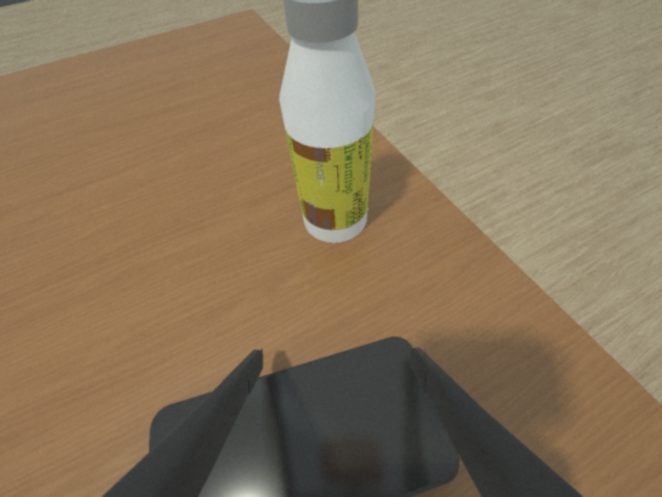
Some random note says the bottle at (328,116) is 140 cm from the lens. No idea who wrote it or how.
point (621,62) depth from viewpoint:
181.3 cm
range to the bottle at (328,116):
14.1 cm
